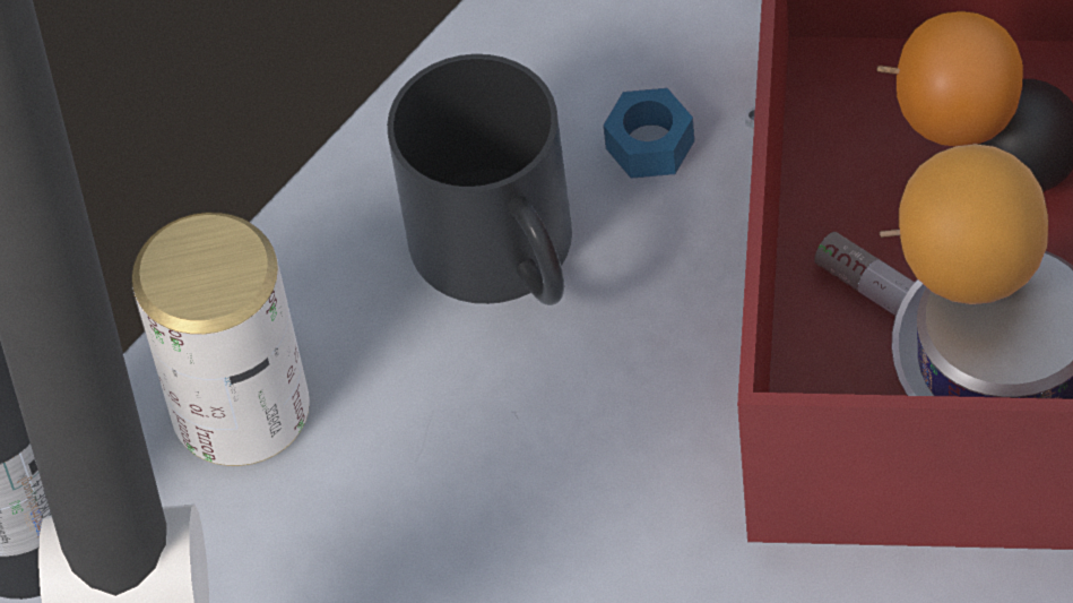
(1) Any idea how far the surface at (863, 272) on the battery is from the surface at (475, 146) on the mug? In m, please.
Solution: 0.2 m.
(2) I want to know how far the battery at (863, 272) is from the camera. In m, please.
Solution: 1.98 m.
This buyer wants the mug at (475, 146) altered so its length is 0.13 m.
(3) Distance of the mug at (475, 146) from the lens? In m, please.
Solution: 2.02 m.
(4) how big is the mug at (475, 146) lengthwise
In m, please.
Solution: 0.12 m.
